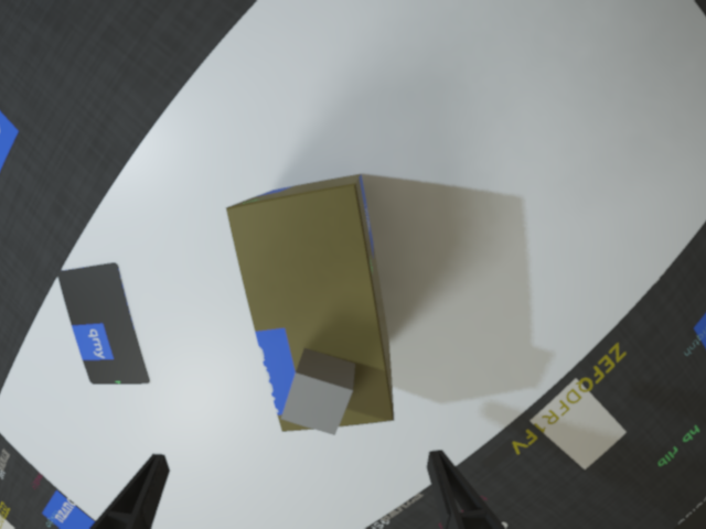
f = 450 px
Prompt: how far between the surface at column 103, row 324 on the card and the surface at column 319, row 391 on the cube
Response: 18.9 cm

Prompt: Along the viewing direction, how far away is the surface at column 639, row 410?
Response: 26.5 cm

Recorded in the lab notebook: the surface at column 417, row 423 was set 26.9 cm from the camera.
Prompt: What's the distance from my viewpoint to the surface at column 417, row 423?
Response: 26.9 cm

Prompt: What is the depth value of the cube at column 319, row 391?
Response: 15.3 cm

